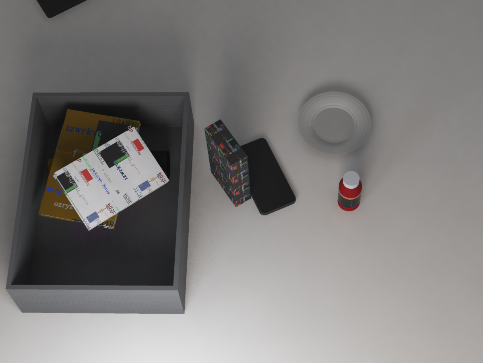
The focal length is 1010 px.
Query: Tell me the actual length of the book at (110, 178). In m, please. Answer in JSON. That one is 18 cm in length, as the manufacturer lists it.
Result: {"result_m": 0.18}
